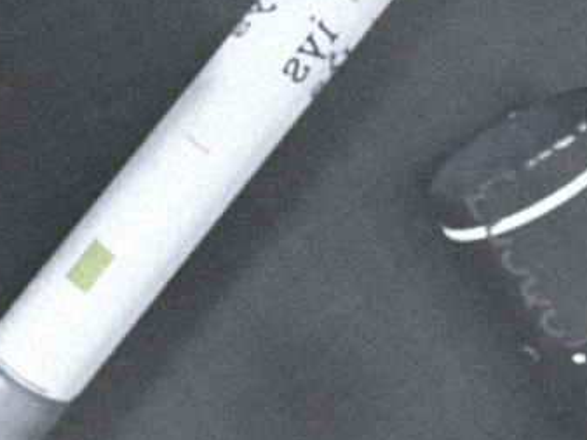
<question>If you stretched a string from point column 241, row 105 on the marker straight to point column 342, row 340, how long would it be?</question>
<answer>approximately 38 millimetres</answer>
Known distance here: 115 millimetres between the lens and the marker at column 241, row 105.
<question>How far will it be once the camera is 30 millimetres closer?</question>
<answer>85 millimetres</answer>
